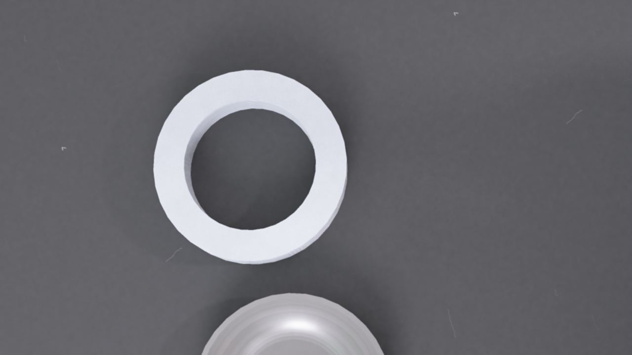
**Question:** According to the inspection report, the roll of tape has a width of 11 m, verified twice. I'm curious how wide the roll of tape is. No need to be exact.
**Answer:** Roughly 11 cm. The 11 m figure must have the wrong number or unit.

